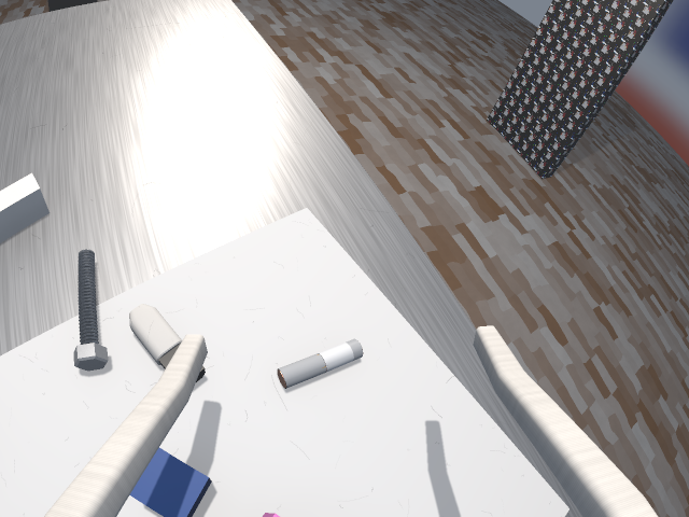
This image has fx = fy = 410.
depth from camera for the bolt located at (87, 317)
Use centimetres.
17.1 centimeters

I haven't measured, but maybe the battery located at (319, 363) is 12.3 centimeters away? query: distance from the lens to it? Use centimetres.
19.3 centimeters

